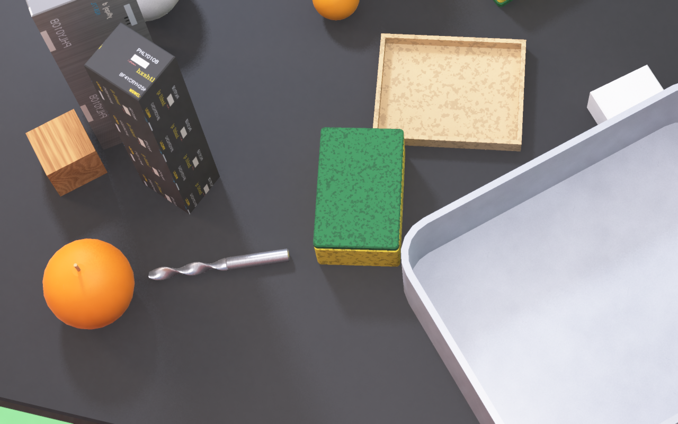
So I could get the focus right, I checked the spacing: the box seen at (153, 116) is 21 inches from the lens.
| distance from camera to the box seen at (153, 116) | 21 inches |
